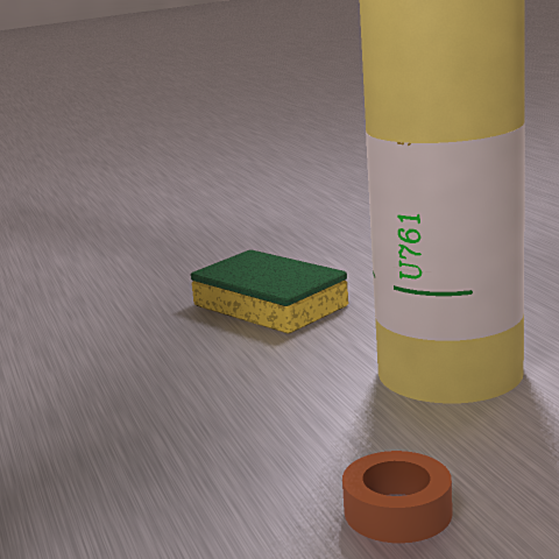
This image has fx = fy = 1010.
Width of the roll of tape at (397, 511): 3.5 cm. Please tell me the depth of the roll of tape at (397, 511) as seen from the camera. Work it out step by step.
Real size ~ 3.5 cm (your figure)
Edge pixels: (344, 496), (451, 496)
Size in pixels = 451 - 344 = 107 px
Depth = focal length * real size / size in pixels = 1010 * 3.5 / 107 = 33.0 cm
